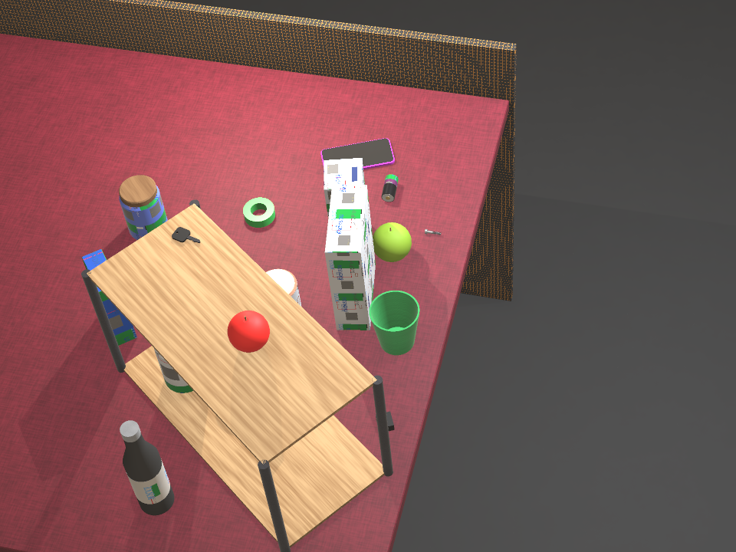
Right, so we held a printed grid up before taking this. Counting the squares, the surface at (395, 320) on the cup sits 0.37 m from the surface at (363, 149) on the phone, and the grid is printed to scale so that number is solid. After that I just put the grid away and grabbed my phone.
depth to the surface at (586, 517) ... 2.65 m.
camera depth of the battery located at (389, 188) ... 2.36 m.
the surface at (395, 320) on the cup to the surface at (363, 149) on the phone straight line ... 0.37 m.
